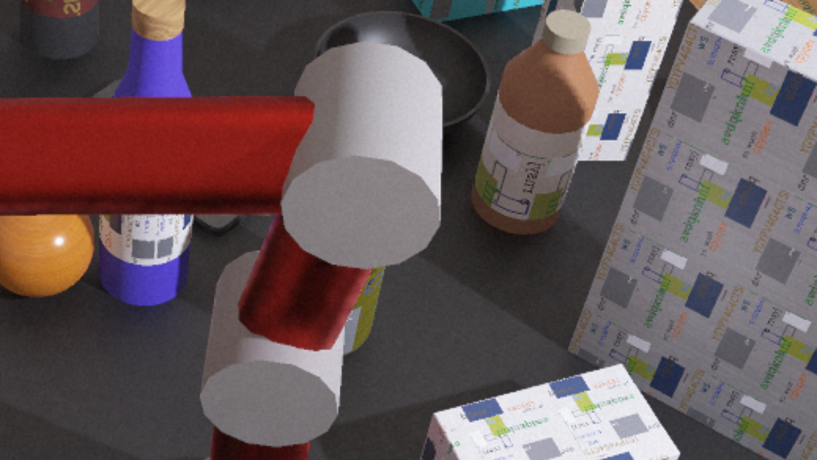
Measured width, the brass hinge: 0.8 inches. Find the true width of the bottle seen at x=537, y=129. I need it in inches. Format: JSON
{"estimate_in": 2.5}
